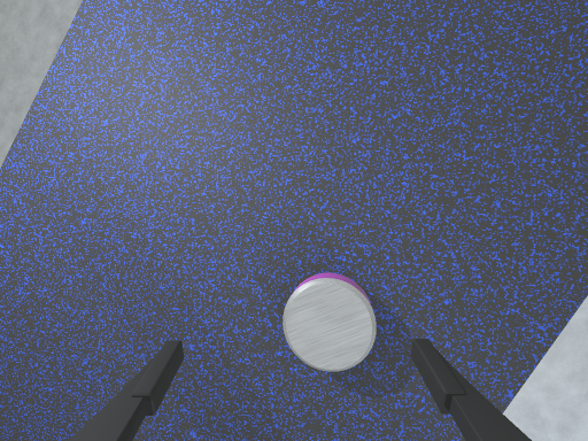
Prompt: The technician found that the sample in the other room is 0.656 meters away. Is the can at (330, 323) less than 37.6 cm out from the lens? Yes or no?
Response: Yes

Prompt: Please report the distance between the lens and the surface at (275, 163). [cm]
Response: Close to 28.7 cm.

